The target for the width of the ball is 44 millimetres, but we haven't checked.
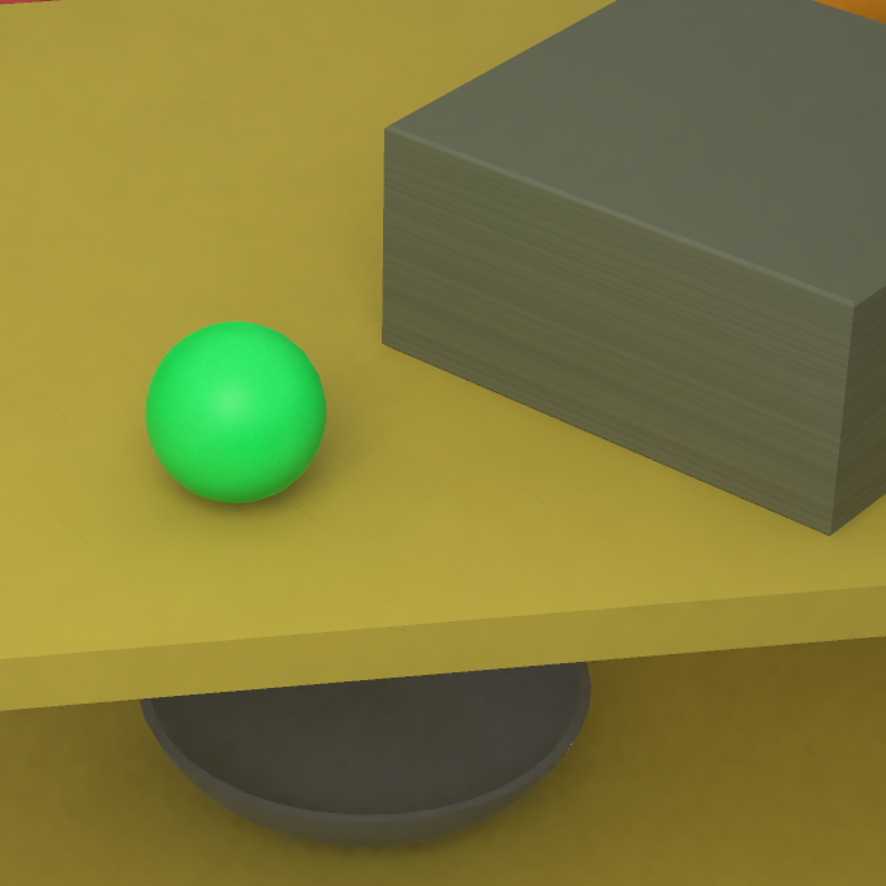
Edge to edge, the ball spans 39 millimetres.
